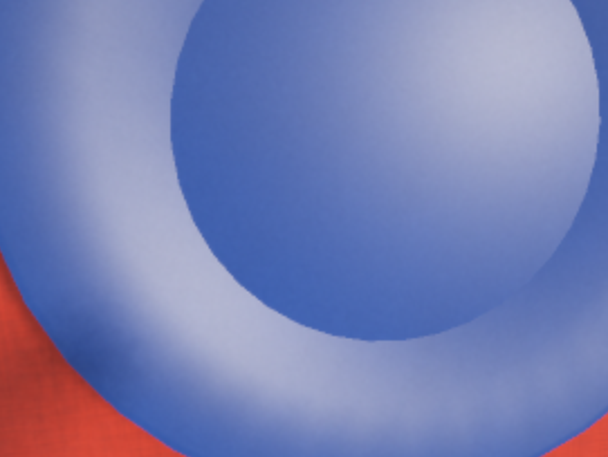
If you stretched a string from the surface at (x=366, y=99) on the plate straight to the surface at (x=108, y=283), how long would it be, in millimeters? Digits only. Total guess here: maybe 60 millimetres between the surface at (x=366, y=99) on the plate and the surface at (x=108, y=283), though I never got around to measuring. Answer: 100
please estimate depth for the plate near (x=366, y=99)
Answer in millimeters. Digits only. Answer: 239
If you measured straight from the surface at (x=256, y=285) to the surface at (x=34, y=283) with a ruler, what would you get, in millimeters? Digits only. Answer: 68
